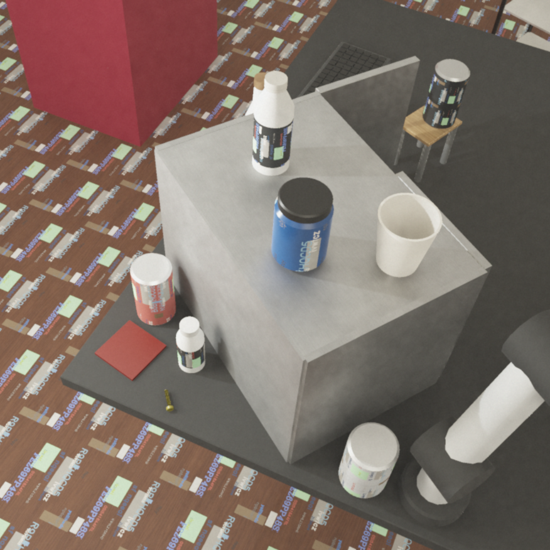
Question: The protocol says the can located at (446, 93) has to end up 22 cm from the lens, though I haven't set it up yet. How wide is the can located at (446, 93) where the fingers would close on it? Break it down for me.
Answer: Depth ≈ 138.7 cm
Edge pixels: (428, 89), (462, 98)
Apparent span = sqrt((462 - 428)^2 + (98 - 89)^2) = 35 px
Focal length ≈ 730 px
Real span = depth * apparent span / focal length = 138.7 * 35 / 730 = 6.7 cm
